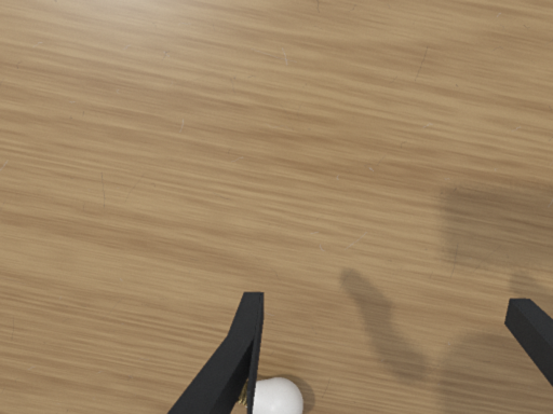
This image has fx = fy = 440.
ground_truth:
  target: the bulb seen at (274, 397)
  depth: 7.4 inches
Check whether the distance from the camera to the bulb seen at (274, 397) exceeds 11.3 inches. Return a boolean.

false

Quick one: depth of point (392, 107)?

roughly 6.5 inches

